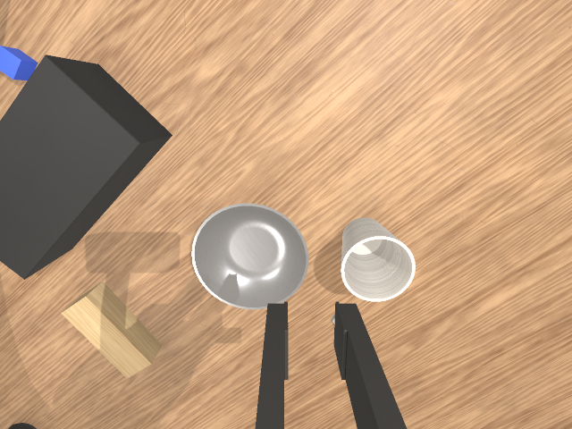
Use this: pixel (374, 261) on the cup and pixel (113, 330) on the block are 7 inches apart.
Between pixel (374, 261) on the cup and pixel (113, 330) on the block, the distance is 7 inches.
